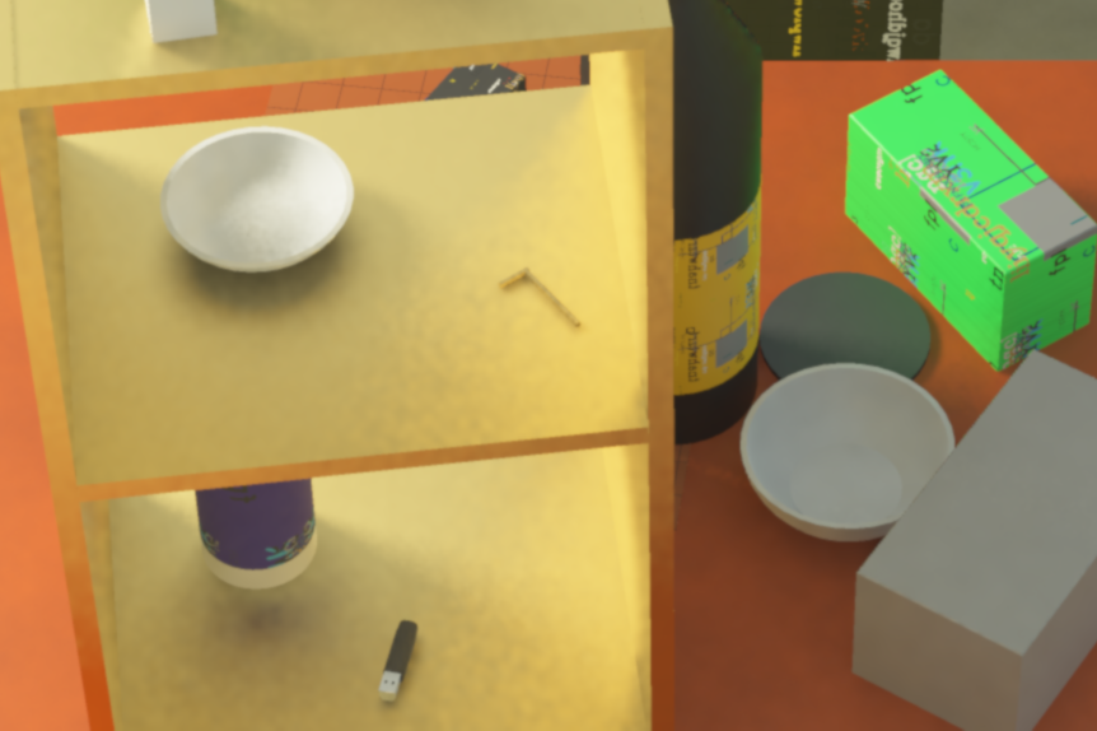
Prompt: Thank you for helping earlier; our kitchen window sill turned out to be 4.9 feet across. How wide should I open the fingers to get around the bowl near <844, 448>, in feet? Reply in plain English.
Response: The width across the bowl near <844, 448> works out to 0.3 feet.

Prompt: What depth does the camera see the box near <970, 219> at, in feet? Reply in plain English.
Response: The distance from the camera to the box near <970, 219> is 7.6 feet.

